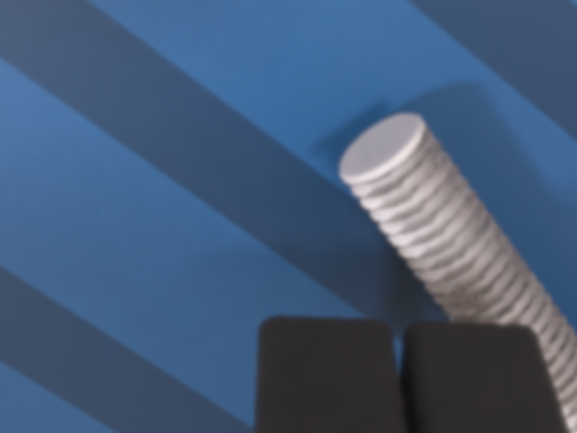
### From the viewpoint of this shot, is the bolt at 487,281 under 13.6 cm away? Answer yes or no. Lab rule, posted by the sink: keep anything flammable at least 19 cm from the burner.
Yes

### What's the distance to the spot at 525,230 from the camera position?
10.4 cm

